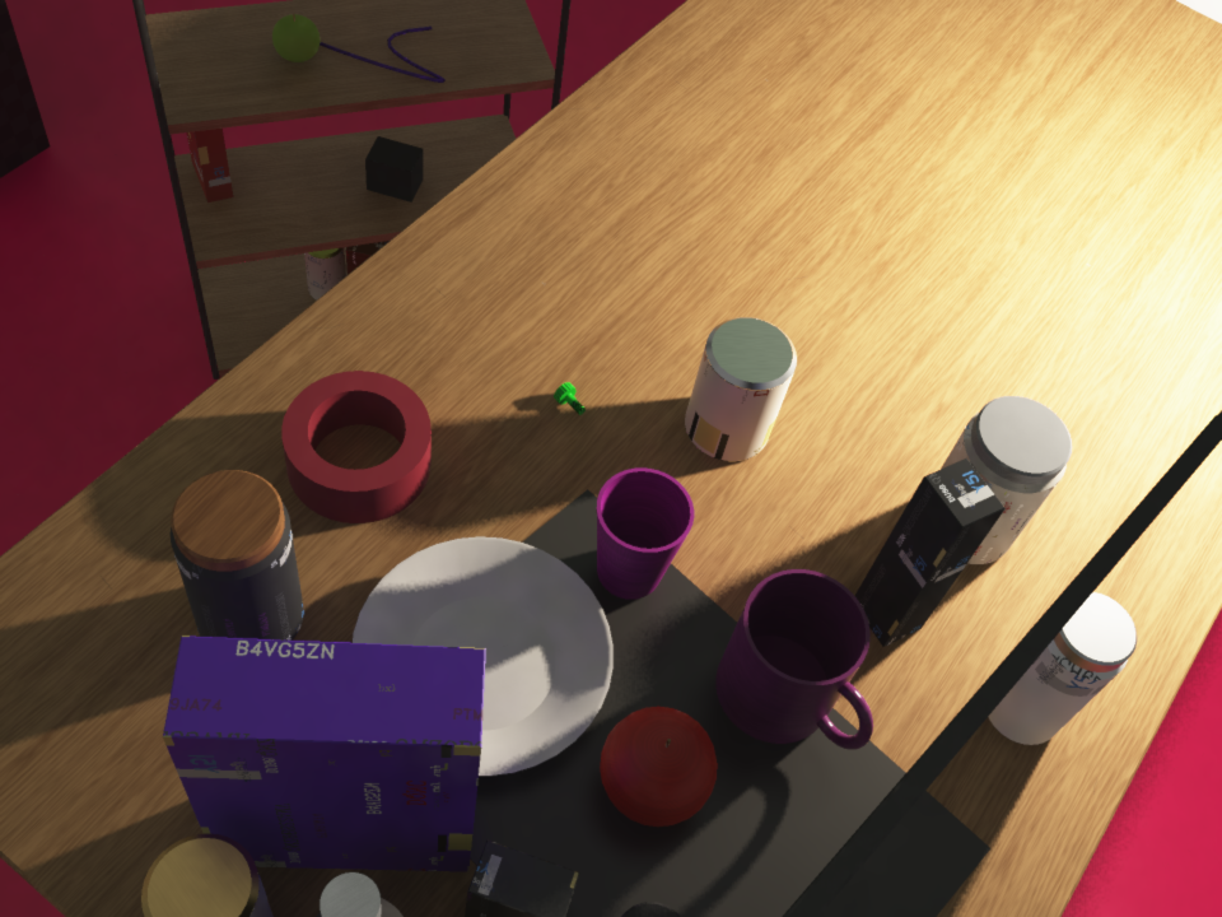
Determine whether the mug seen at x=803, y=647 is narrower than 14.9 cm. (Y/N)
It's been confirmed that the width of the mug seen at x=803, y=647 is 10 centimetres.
Y
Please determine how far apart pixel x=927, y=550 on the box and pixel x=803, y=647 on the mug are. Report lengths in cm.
14.1 cm
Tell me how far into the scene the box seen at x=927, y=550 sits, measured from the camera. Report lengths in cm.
92.7 cm
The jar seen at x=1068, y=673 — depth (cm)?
89.9 cm
